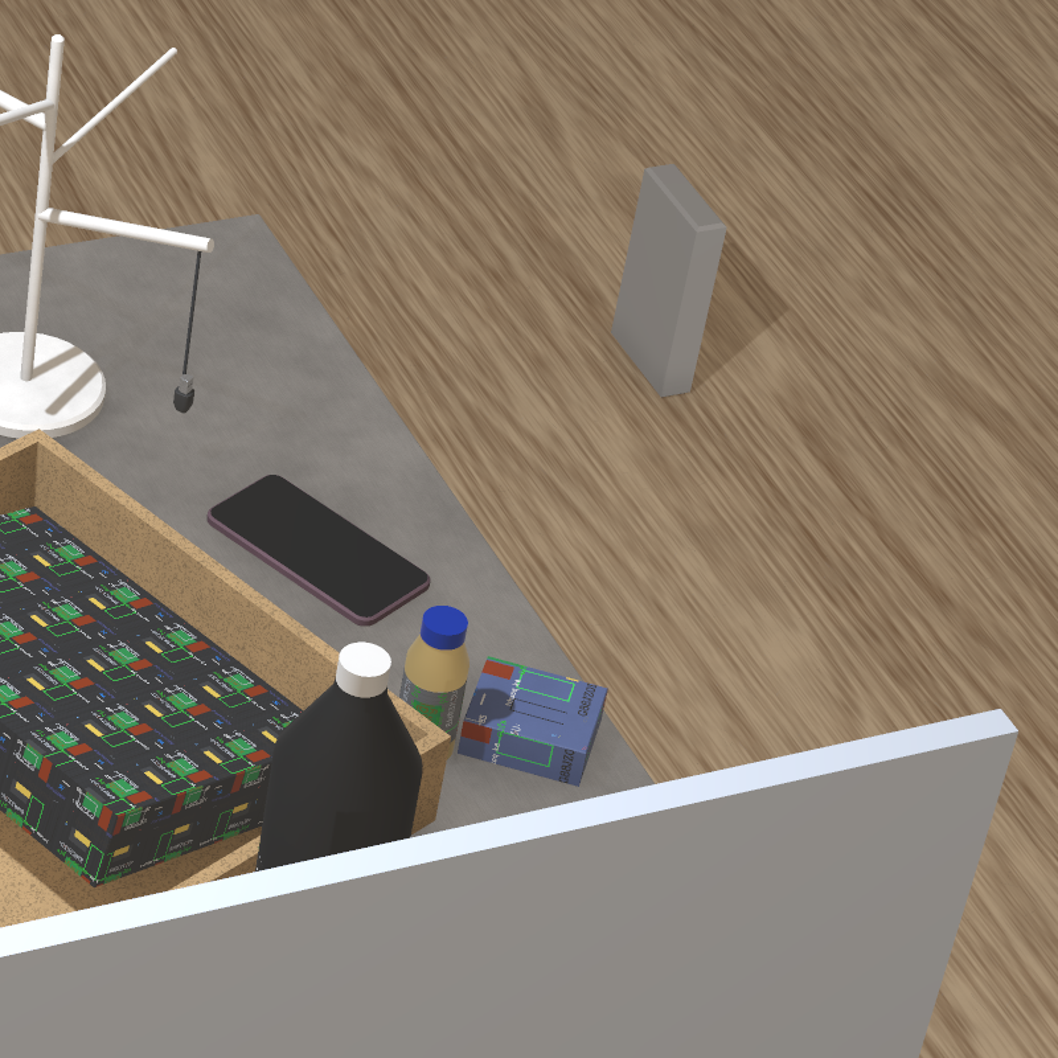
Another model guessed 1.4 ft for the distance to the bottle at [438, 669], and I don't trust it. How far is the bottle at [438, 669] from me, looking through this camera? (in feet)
around 8.8 ft
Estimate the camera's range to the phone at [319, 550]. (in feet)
around 9.5 ft
